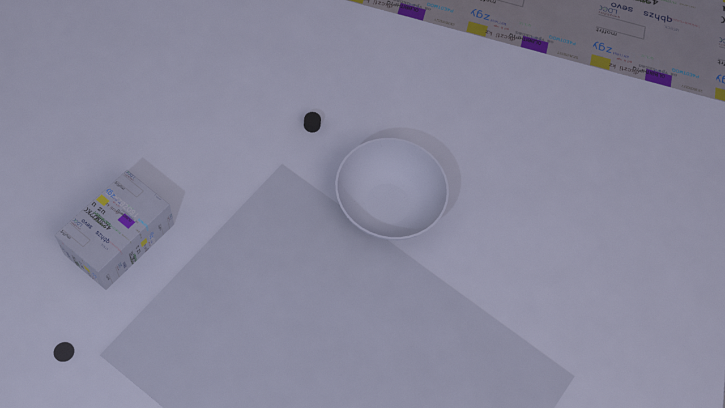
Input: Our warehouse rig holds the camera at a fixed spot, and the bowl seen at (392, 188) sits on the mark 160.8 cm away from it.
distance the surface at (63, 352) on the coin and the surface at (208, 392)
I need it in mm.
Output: ~241 mm.
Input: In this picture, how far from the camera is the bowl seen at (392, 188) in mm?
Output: 1608 mm.
